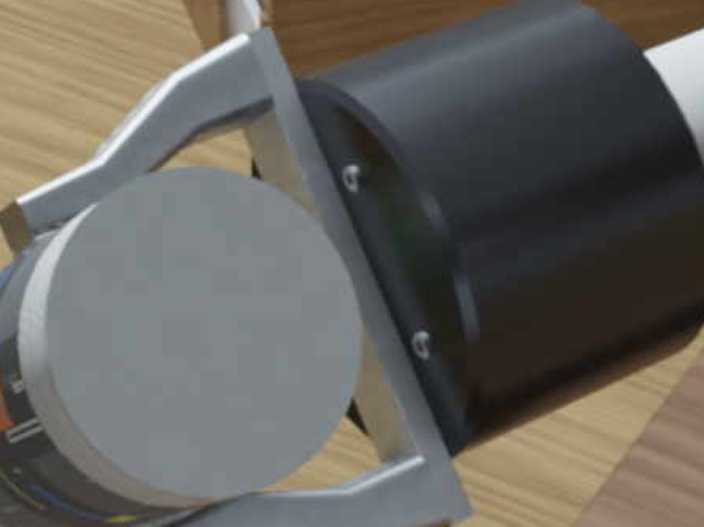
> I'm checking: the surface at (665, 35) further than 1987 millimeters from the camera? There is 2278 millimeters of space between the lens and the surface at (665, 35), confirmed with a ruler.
yes
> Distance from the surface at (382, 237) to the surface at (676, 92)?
approximately 99 millimeters
